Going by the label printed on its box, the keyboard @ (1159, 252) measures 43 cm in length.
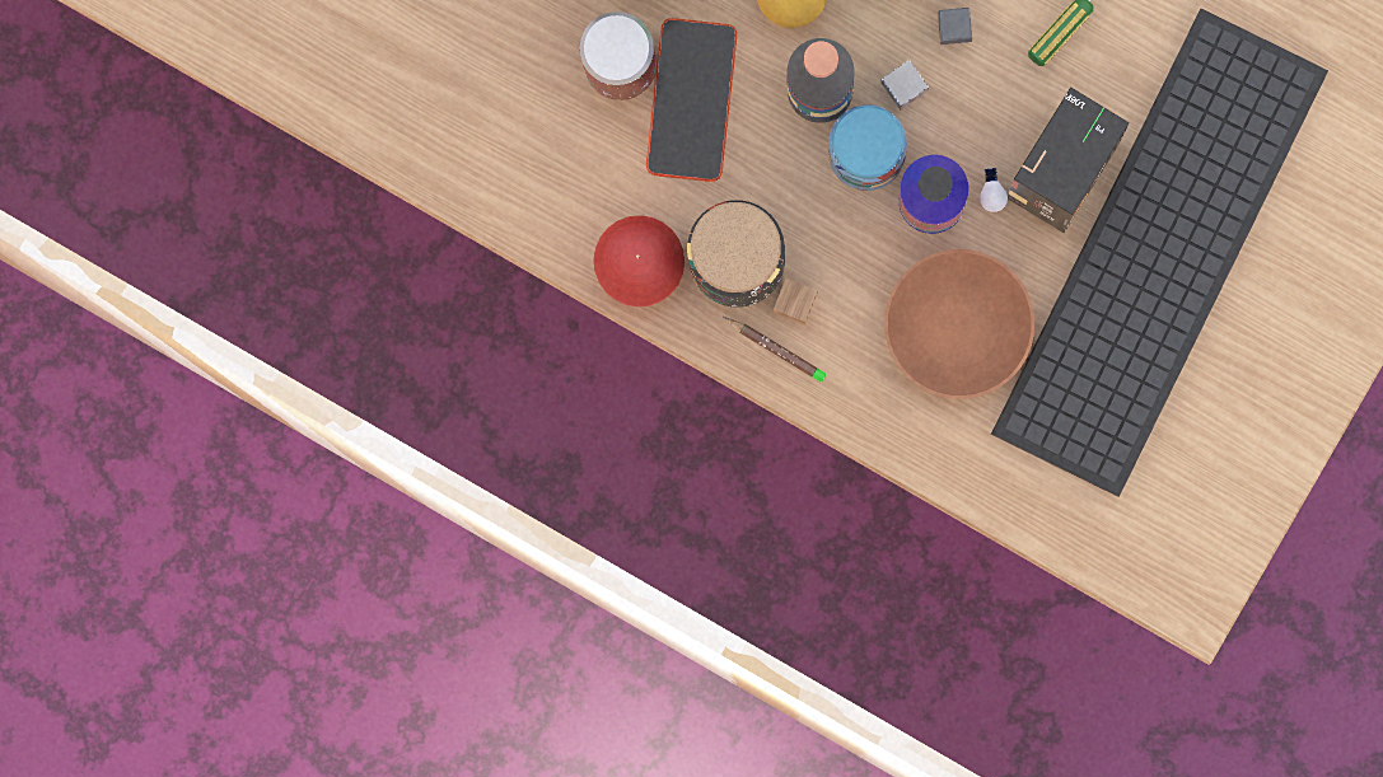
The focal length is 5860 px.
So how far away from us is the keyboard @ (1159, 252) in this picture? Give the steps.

Real size ≈ 43.0 cm (from the question)
Opposite edges: (1055, 464), (1264, 40)
Size in the image = √((1264 − 1055)² + (464 − 40)²) = 473 px
Distance from the camera = focal length × real size / size in the image = 5860 × 43.0 / 473 = 532.7 cm
